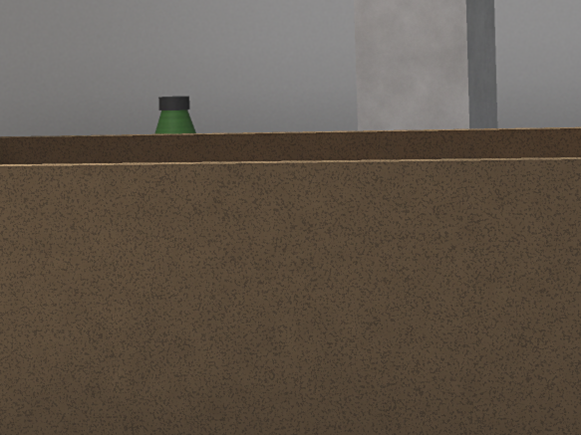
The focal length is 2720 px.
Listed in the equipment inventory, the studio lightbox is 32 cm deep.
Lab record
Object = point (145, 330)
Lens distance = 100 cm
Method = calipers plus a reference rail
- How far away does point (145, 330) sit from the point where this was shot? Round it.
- I'll go with the given 100 cm.
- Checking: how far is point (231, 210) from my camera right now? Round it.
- It's 98 cm away.
